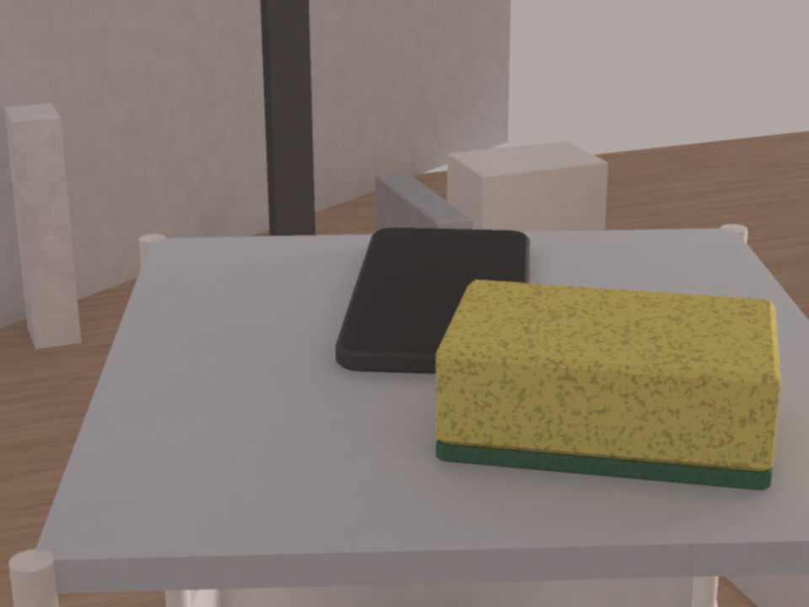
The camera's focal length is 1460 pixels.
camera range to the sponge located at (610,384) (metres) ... 0.443
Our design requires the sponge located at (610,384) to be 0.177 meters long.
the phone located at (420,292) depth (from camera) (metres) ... 0.584
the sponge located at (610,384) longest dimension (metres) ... 0.104
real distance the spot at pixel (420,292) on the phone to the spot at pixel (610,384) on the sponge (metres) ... 0.155
